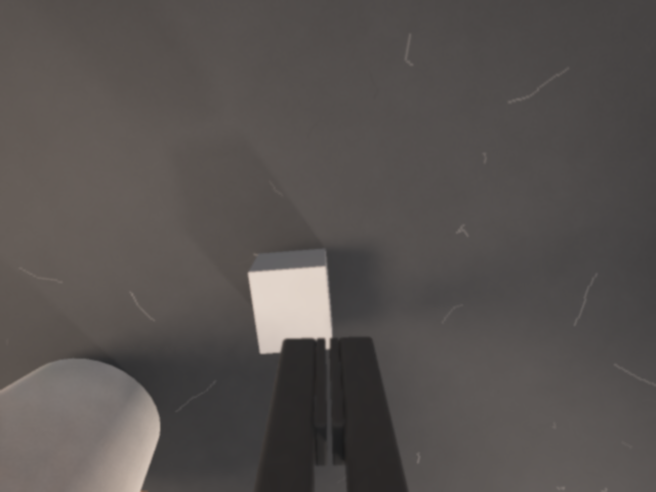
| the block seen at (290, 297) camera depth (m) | 0.115 |
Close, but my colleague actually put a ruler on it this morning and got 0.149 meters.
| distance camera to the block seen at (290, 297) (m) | 0.149 |
